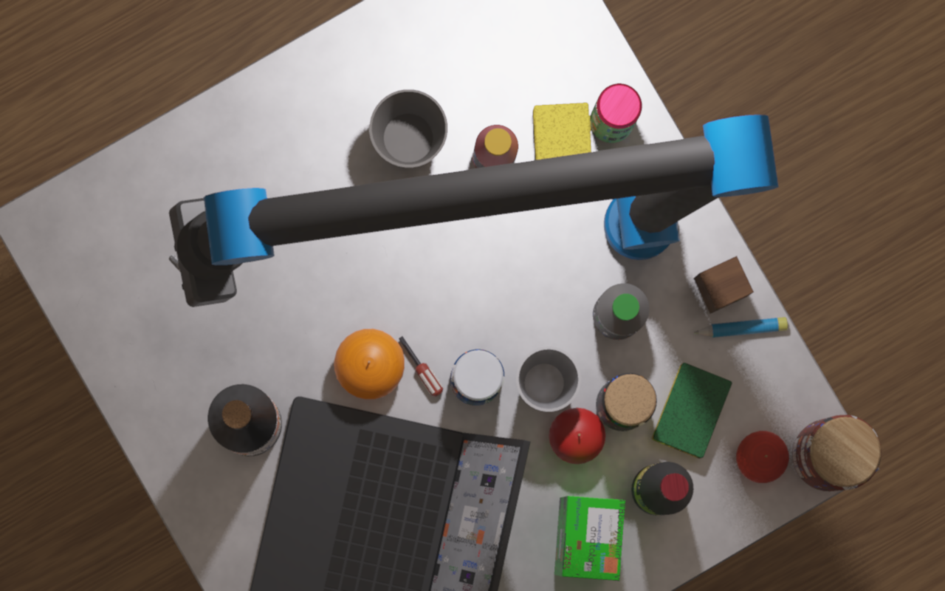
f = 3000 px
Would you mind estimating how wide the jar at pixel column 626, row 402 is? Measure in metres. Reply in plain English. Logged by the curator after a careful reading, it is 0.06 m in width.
The width across the jar at pixel column 626, row 402 works out to 0.06 m.
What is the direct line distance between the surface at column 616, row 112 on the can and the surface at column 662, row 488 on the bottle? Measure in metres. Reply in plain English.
Going straight from the surface at column 616, row 112 on the can to the surface at column 662, row 488 on the bottle covers 0.37 m.
